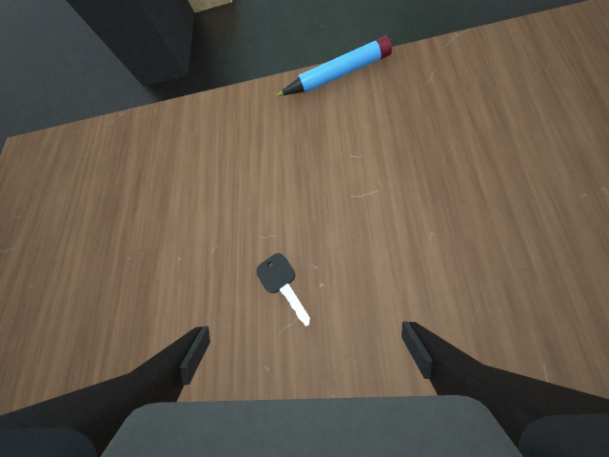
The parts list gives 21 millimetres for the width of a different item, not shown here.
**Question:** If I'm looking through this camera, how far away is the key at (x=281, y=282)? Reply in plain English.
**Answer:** The distance between the lens and the key at (x=281, y=282) is 212 millimetres.

